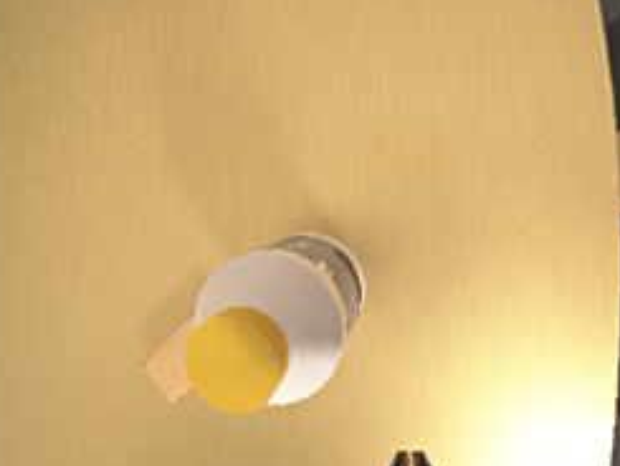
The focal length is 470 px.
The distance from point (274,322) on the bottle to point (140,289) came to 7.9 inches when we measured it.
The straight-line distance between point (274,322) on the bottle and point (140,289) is 7.9 inches.
